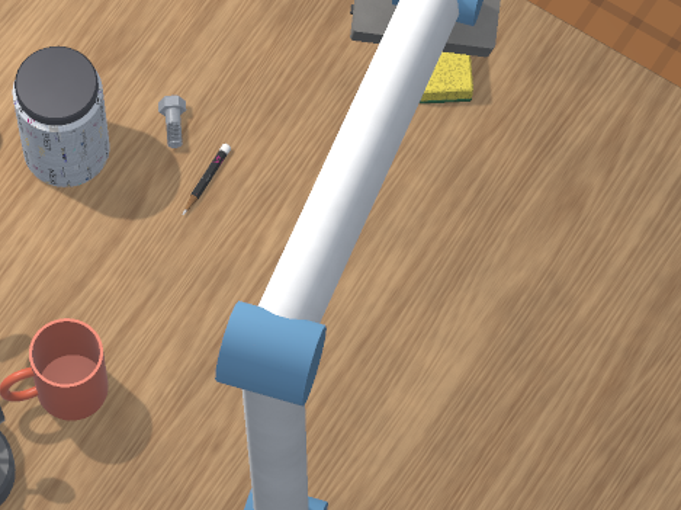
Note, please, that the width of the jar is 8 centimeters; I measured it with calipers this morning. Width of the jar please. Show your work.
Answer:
Actual size = 8.0 cm, as given
No estimate is needed, so the answer is 8.0 cm.
